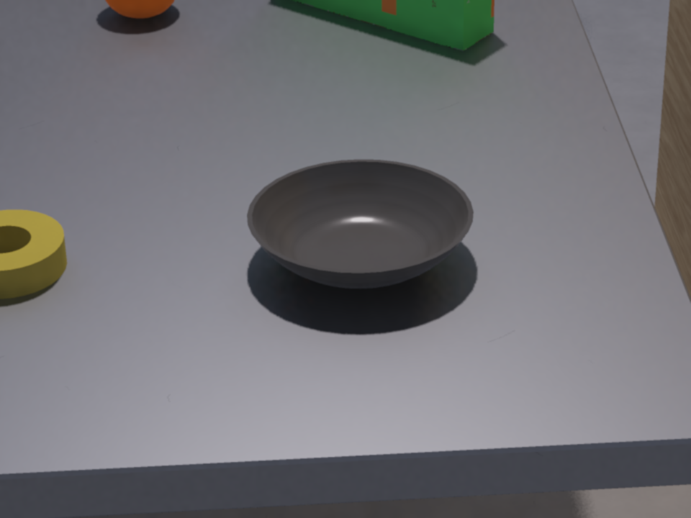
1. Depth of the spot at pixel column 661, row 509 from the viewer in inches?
80.7 inches
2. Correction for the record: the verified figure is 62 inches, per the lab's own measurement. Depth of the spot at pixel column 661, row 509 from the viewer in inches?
62 inches
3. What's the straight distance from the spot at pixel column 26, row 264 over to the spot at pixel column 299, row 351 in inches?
5.2 inches
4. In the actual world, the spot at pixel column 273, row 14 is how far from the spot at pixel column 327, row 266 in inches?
11.3 inches
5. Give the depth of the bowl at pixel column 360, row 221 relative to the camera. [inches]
34.8 inches
